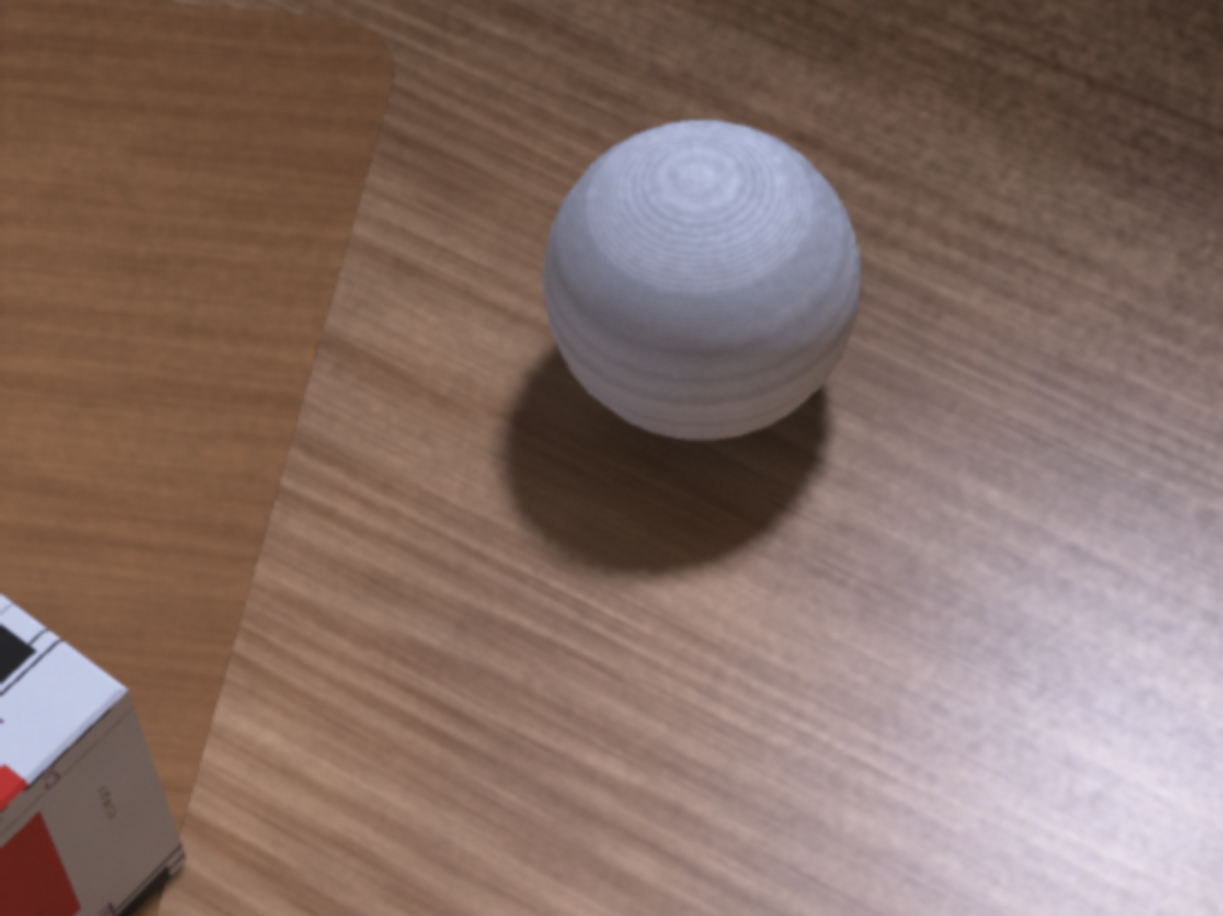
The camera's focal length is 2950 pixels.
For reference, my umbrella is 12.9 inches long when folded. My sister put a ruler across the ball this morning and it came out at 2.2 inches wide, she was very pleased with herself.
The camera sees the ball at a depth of 19.9 inches.
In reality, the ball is 2.2 inches wide.
